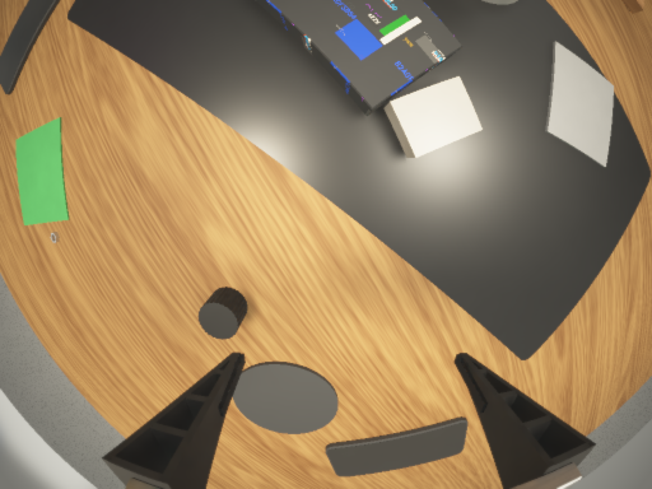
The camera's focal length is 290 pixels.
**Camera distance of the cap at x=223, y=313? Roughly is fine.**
~7 inches

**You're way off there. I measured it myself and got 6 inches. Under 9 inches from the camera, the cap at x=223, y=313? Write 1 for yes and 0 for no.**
1

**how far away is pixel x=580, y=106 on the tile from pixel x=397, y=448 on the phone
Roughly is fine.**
~12 inches

